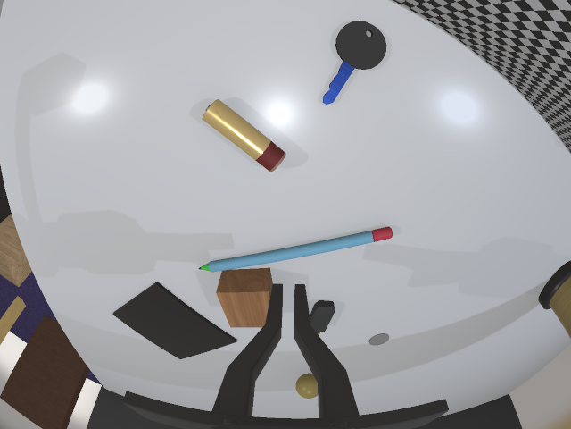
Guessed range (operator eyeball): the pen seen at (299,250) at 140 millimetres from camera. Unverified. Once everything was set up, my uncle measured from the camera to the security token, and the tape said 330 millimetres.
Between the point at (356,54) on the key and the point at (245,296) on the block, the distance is 172 millimetres.
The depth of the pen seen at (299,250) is 179 millimetres.
